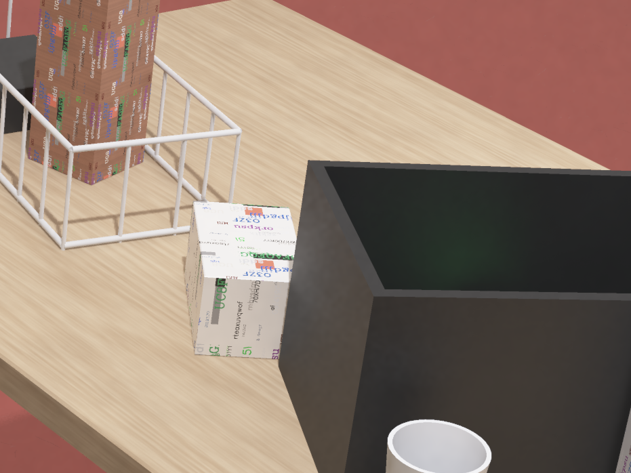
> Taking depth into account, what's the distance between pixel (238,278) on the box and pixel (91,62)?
roughly 1 foot
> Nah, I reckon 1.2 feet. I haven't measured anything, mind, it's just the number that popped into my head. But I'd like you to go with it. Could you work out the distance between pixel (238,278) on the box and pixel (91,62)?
roughly 1 foot
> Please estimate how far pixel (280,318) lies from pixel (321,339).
roughly 0.4 feet
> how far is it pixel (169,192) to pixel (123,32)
roughly 0.5 feet
